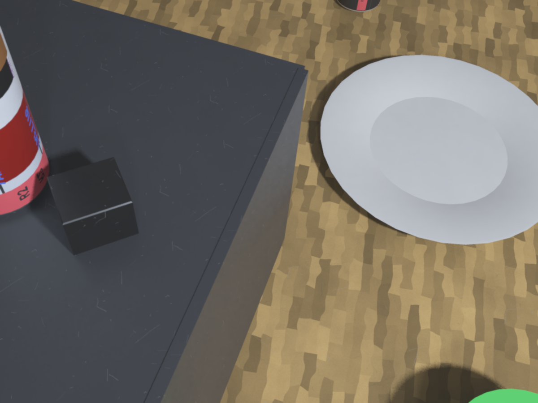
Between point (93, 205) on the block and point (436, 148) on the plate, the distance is 41.8 centimeters.
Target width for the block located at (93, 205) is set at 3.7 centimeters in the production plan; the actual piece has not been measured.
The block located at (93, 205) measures 3.4 centimeters across.
